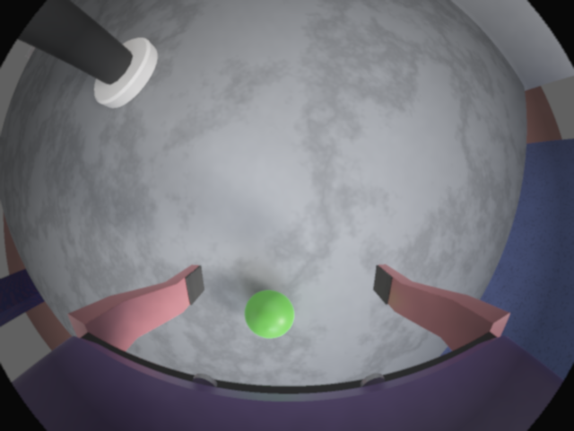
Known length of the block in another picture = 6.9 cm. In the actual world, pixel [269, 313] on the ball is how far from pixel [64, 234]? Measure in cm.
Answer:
Just about 31.7 cm.
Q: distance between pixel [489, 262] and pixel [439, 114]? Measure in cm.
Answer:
Around 22.3 cm.
